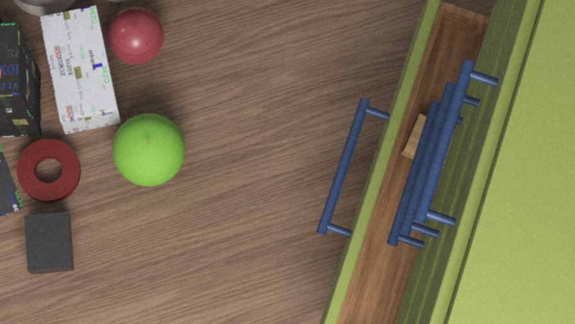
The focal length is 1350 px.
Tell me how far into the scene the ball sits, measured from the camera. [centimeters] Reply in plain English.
Close to 153 centimetres.
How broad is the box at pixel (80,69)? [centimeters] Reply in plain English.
Around 6 centimetres, I'd say.
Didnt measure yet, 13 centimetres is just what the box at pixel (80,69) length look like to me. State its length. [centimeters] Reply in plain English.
around 14 centimetres
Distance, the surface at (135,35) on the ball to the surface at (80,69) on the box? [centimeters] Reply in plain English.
I get 7 centimetres.
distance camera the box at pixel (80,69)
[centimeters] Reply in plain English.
Approximately 151 centimetres.
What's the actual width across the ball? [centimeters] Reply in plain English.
Around 6 centimetres, I'd say.
